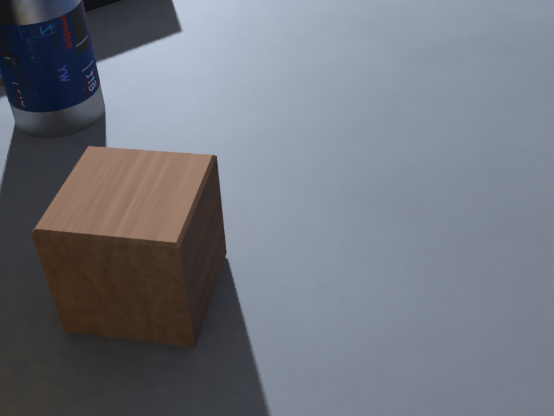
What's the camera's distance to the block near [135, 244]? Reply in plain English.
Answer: The block near [135, 244] has a depth from the camera of 21 cm.
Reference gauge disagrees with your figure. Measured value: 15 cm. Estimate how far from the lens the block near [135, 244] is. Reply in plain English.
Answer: Measured from the camera, the block near [135, 244] is 15 cm away.
